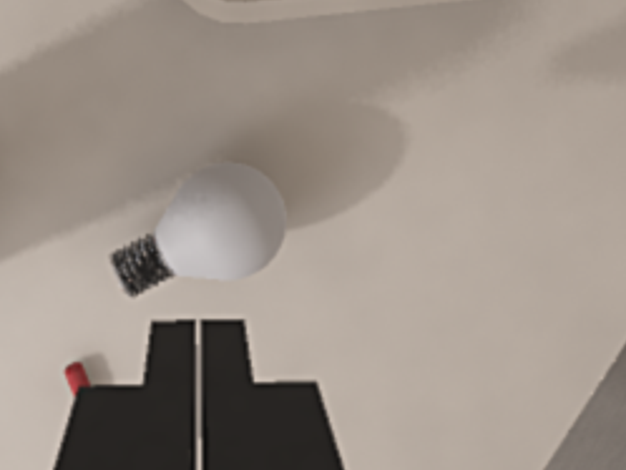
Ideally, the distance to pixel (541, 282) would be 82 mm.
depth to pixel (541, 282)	276 mm.
